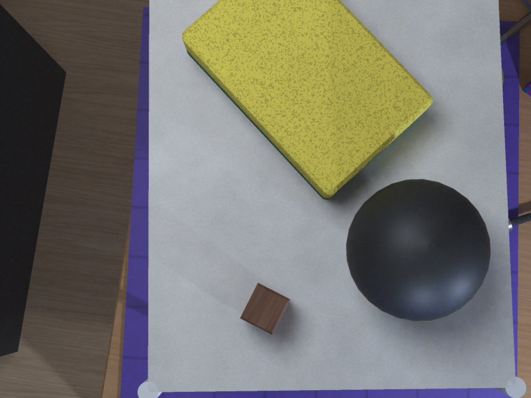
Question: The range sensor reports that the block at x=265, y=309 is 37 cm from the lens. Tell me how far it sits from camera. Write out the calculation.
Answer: Depth = 37.0 cm (your figure)
Answer: 37.0 cm
